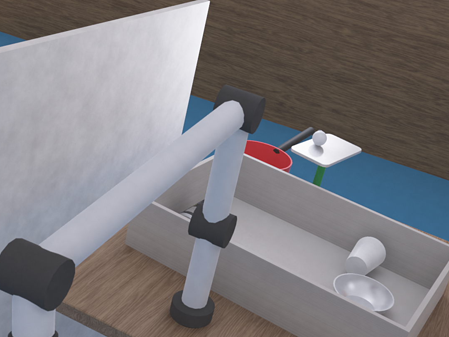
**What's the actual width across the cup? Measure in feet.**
0.2

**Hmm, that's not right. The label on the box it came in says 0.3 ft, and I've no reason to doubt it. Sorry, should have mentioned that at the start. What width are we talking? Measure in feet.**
0.3

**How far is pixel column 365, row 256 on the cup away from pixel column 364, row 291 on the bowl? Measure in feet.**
0.4

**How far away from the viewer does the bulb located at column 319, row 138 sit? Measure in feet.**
8.1

